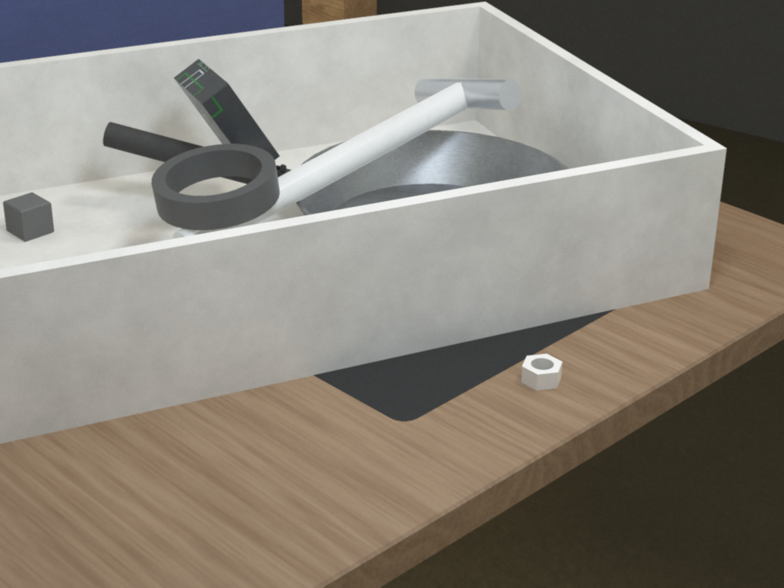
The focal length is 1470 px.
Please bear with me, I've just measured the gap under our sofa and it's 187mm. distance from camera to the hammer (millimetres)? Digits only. 1231
